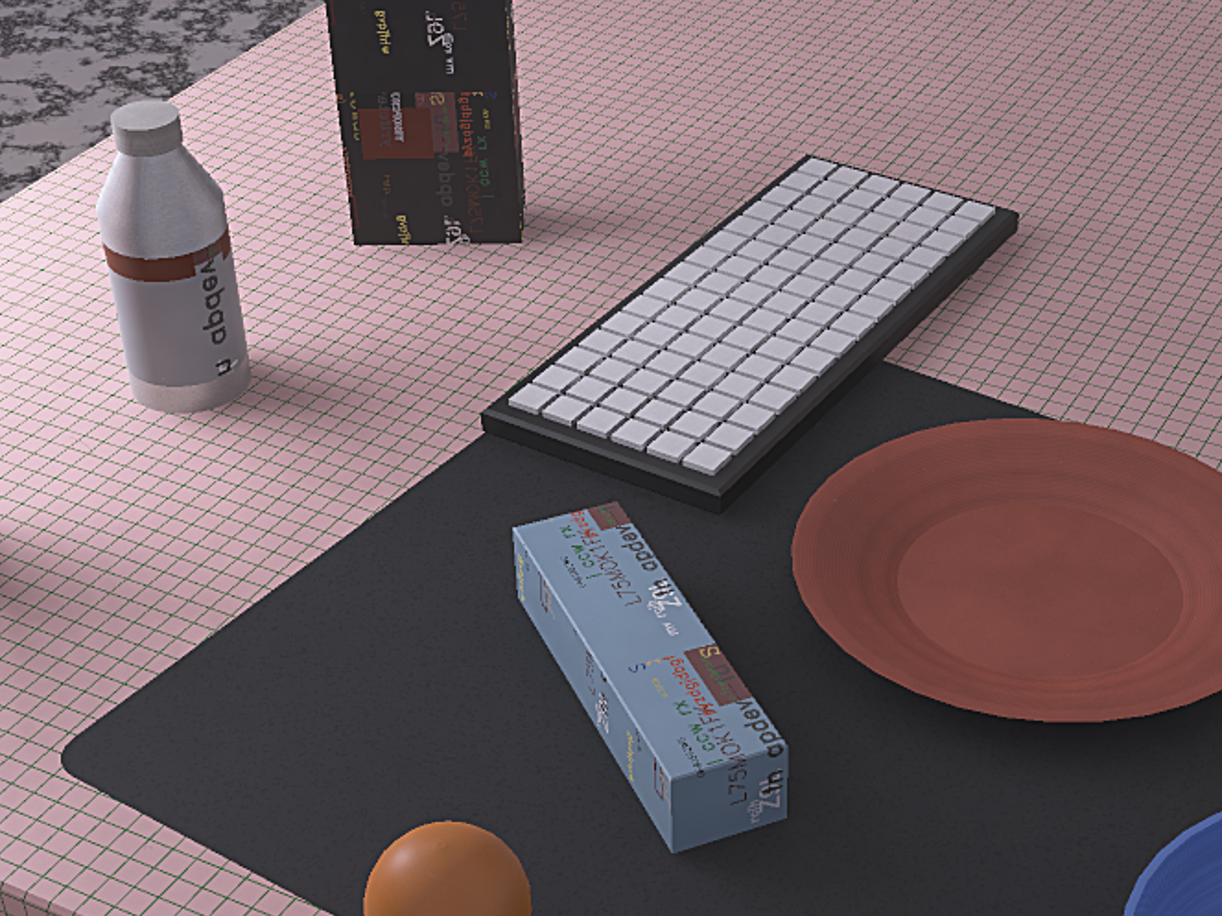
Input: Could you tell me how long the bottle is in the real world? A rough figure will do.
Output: approx. 15 cm
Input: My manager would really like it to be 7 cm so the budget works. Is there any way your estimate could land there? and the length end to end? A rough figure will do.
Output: approx. 15 cm
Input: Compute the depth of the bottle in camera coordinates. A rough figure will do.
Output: approx. 102 cm
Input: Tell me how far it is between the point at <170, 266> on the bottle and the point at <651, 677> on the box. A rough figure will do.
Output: approx. 33 cm
